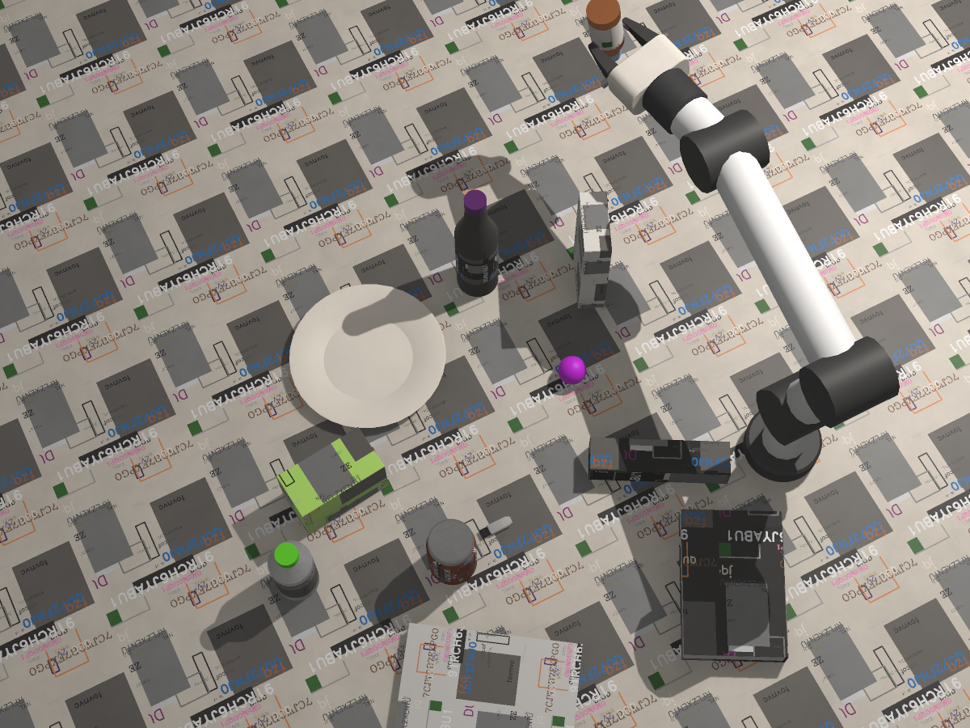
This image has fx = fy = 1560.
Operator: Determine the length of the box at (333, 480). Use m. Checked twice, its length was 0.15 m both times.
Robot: 0.15 m.
